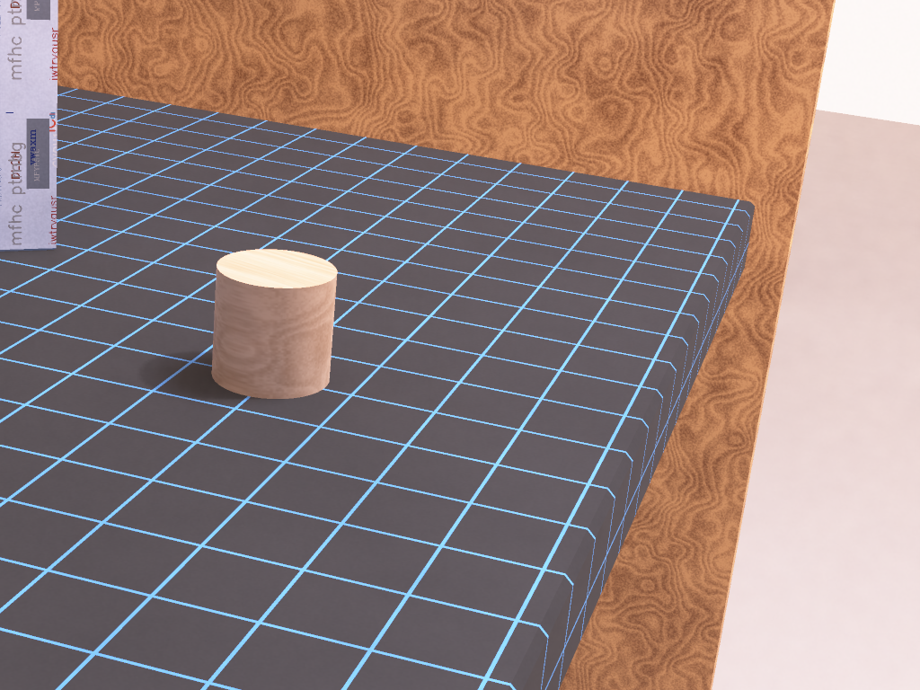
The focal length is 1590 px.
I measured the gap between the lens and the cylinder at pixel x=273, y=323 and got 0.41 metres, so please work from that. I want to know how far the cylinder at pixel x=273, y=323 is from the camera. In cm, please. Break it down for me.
Depth = 41.0 cm, as given
There's nothing to calculate: the depth is 41.0 cm.
